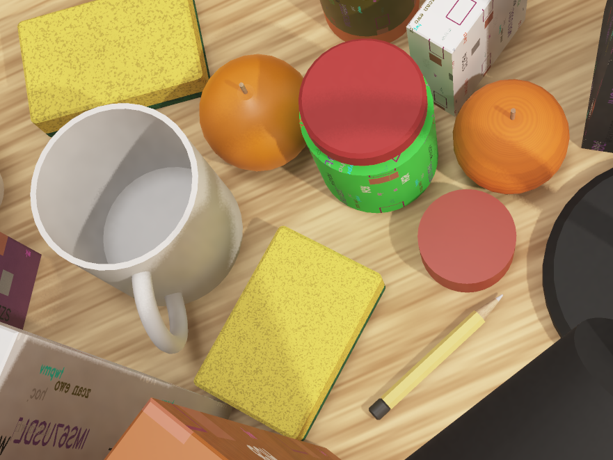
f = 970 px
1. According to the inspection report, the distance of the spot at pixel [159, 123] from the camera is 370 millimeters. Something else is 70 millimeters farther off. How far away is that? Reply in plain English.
That comes to 440 millimeters.
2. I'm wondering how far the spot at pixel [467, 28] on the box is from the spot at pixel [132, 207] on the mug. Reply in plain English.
Straight line: 166 millimeters.
